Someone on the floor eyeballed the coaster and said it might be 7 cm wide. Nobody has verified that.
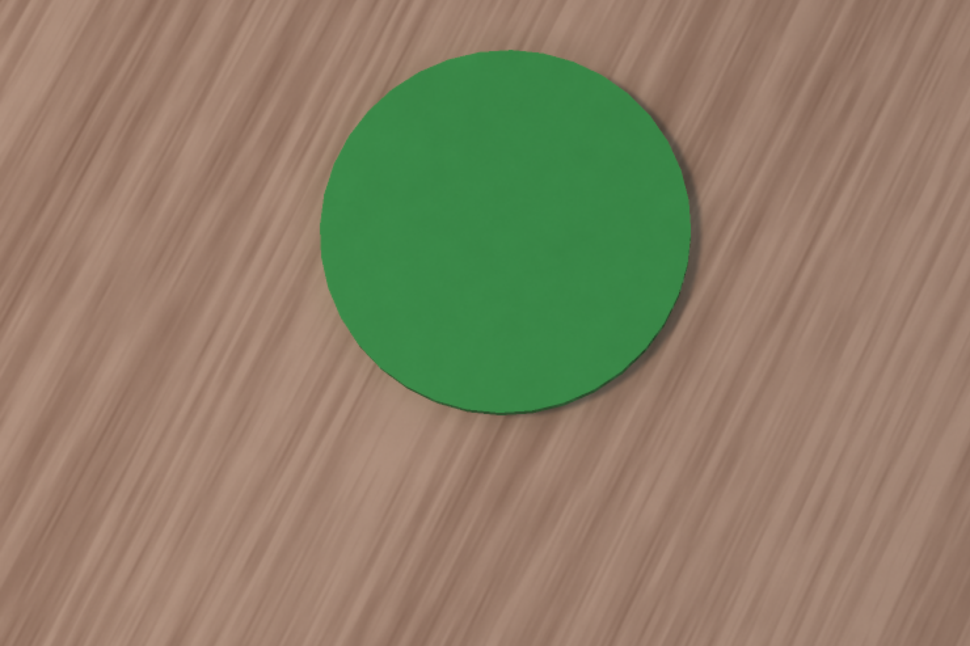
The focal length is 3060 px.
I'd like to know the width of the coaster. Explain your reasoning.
Distance: about 72.0 cm
Edges: (320, 232), (690, 232)
Apparent span = 690 - 320 = 370 px
Actual span = distance * apparent span / focal length = 72.0 * 370 / 3060 = 8.7 cm
